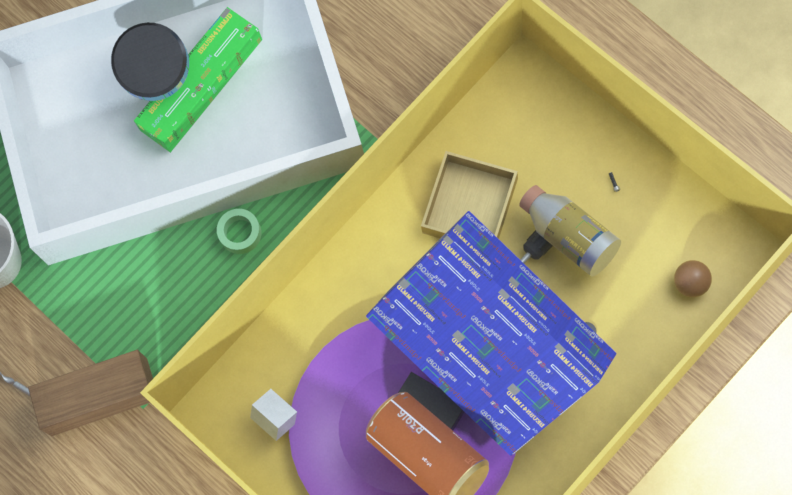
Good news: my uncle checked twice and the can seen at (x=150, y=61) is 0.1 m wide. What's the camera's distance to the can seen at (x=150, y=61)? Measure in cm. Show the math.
Real span = 10.0 cm (from the question)
Edge pixels: (122, 33), (178, 89)
Span in the image = √((178 − 122)² + (89 − 33)²) = 79 px
Focal length ≈ 1700 px
Depth = focal length × real span ÷ span in the image = 1700 × 10.0 ÷ 79 = 215.2 cm
